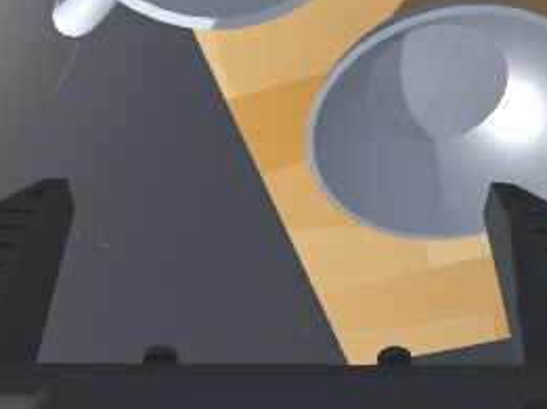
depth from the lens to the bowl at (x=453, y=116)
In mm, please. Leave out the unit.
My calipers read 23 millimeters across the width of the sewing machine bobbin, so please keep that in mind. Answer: 283
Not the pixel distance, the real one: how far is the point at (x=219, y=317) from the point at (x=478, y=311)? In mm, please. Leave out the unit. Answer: 146
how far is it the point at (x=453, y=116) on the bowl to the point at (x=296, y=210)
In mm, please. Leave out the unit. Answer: 90
